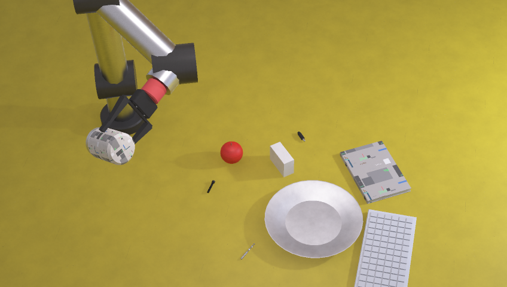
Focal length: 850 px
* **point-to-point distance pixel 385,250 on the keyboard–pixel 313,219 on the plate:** 0.21 meters
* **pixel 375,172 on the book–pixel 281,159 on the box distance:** 0.27 meters
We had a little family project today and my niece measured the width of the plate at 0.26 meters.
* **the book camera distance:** 2.39 meters
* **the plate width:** 0.26 meters
